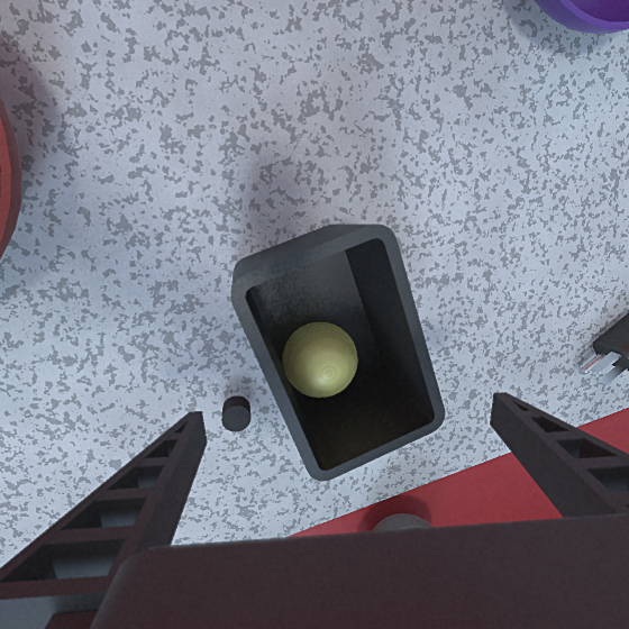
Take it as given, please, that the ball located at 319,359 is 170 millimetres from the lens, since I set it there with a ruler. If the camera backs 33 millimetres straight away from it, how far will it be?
203 millimetres.
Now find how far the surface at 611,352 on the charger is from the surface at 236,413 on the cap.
245 millimetres.
